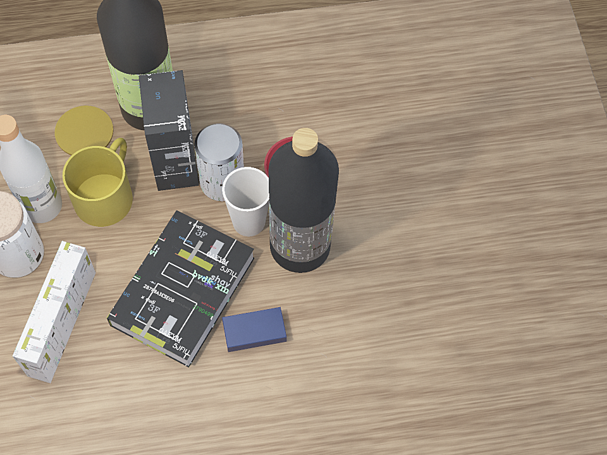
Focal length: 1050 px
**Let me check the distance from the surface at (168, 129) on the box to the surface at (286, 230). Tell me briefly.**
Somewhere around 0.21 m.

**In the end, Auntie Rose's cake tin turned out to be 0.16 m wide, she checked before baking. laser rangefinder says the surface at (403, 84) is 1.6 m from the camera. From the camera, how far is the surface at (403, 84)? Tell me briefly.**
It's 1.6 m, as stated.

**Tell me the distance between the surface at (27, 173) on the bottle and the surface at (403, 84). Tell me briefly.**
Straight line: 0.58 m.

